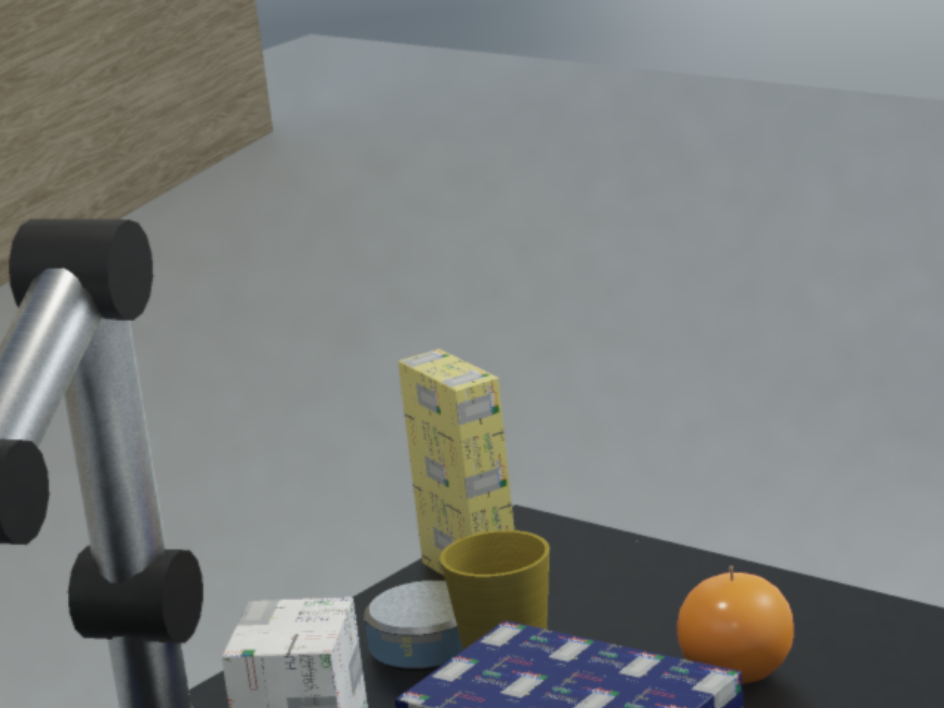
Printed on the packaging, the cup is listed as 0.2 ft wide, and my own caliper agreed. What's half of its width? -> 0.1 ft.
